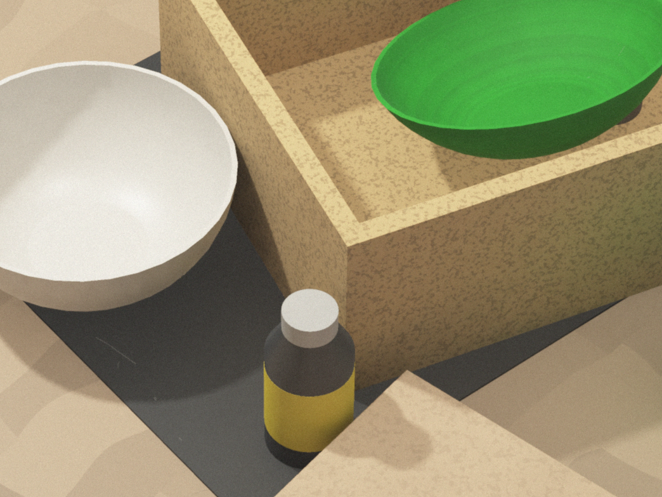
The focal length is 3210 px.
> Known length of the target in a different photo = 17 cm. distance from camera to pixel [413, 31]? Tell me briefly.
The distance between the lens and pixel [413, 31] is 192 cm.
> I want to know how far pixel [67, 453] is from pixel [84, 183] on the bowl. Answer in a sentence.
The segment joining pixel [84, 183] on the bowl and pixel [67, 453] has a length of 20 cm.
